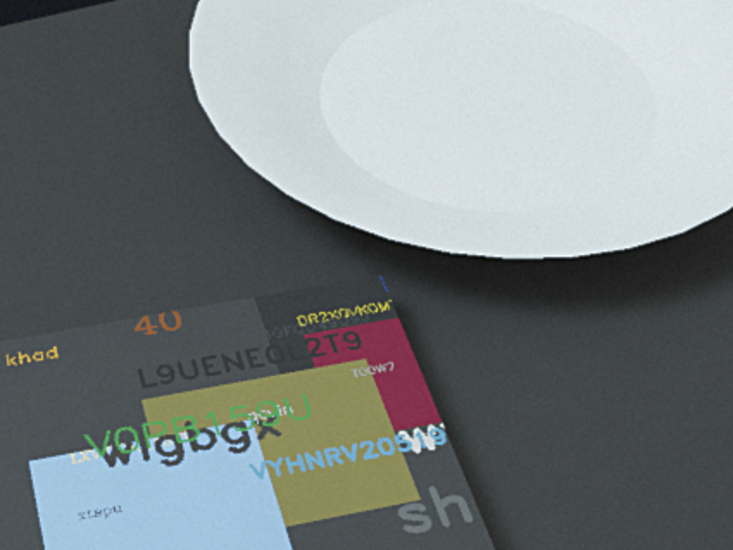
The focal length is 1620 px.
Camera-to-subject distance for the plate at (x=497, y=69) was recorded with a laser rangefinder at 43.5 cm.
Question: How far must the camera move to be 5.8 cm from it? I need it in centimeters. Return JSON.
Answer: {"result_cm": 37.7}

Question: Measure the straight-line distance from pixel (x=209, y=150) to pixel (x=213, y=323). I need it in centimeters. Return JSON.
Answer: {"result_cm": 7.1}

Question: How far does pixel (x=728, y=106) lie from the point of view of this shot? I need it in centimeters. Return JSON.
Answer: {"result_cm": 41.5}

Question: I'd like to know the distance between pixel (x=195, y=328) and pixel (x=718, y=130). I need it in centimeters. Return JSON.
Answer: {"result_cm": 14.5}

